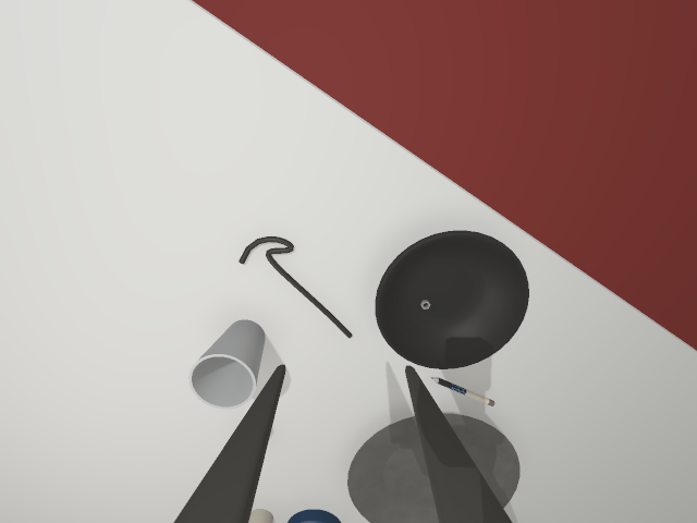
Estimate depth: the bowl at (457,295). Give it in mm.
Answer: 398 mm.
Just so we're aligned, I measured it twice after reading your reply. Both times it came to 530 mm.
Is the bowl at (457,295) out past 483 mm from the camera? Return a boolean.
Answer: True
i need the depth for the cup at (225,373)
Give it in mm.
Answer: 514 mm.
